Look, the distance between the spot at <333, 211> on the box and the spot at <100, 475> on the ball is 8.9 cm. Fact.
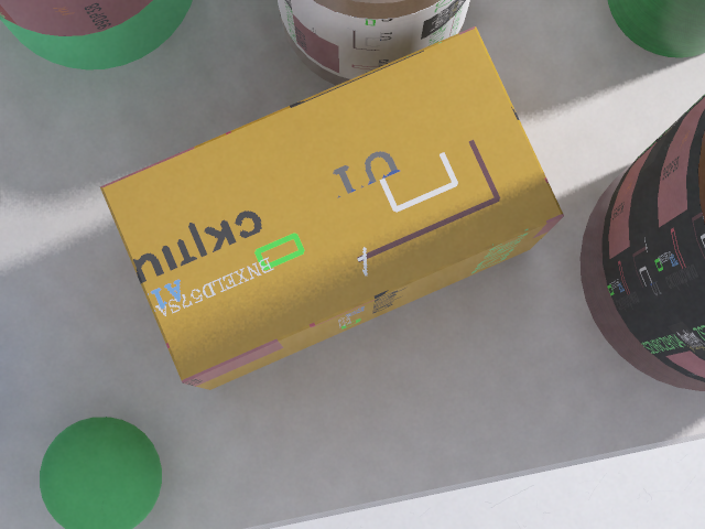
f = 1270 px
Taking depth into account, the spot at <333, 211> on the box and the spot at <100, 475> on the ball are 8.9 cm apart.
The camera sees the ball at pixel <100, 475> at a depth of 31.5 cm.
